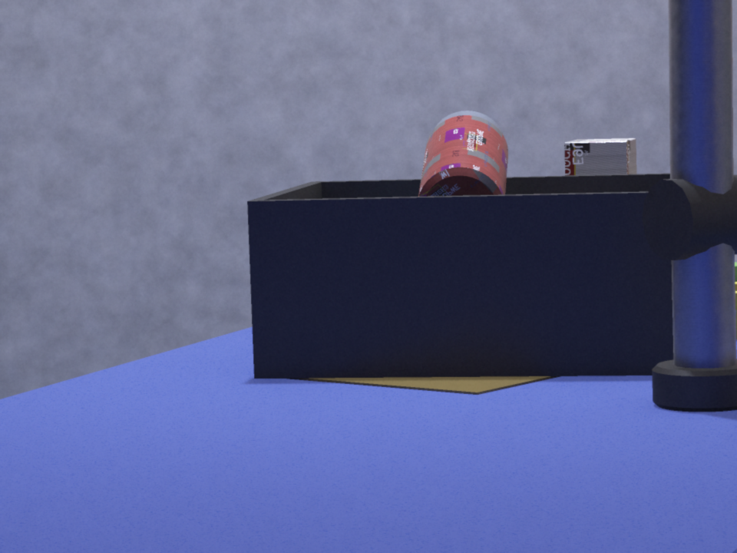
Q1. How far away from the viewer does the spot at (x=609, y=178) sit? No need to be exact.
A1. 8 ft.

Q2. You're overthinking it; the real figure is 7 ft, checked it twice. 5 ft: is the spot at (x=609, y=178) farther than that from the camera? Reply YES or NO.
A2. YES.

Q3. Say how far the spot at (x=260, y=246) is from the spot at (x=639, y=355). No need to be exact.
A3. 1 ft.

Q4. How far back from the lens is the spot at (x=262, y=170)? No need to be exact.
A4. 14 ft.

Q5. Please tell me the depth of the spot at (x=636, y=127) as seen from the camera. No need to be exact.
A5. 14 ft.

